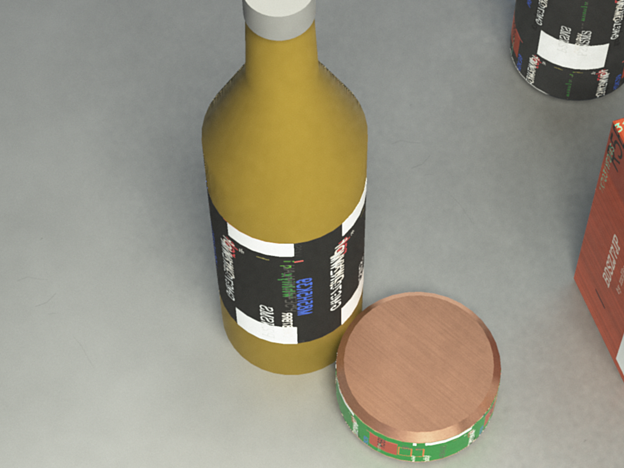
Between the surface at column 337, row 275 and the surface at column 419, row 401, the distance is 8.7 cm.
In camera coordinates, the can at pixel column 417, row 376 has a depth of 97.8 cm.
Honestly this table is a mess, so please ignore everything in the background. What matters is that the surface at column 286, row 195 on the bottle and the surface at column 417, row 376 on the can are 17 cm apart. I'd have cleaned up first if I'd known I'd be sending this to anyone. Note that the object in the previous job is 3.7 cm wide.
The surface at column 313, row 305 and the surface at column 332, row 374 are 8.1 cm apart.
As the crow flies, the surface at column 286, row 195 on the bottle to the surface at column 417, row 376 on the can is 17 cm.
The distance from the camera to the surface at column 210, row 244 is 105.3 cm.
